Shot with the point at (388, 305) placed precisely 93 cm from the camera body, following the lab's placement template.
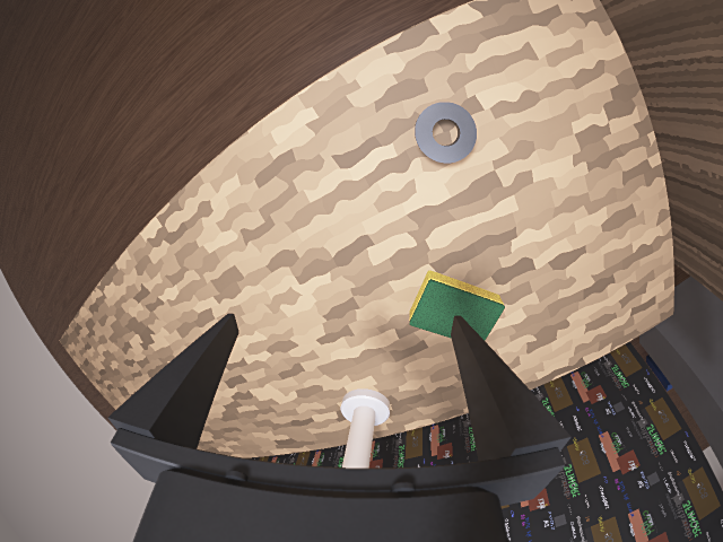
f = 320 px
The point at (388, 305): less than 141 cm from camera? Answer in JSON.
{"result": true}

